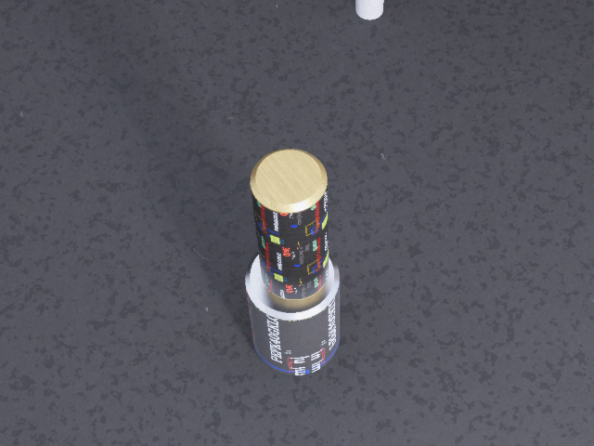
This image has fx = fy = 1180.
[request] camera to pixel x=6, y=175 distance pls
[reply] 111.2 cm
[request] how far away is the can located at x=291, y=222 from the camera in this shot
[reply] 80.7 cm
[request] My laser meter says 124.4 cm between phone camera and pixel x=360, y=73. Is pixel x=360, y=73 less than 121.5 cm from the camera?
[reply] No
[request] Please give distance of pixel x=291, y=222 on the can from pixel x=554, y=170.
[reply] 40.7 cm
